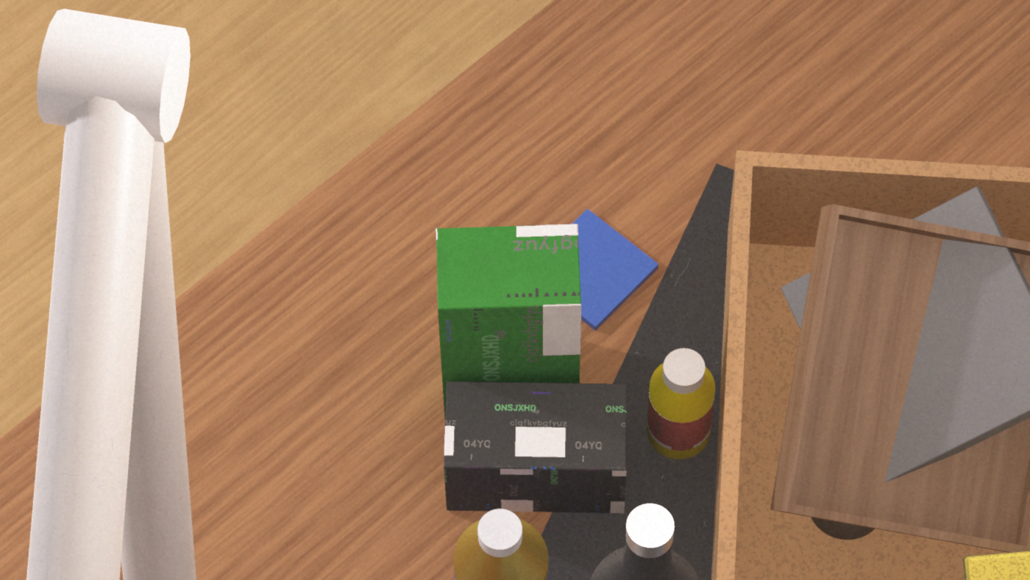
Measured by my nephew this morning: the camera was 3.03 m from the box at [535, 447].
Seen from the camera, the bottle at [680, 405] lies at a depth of 3.04 m.
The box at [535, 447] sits 3.03 m from the camera.
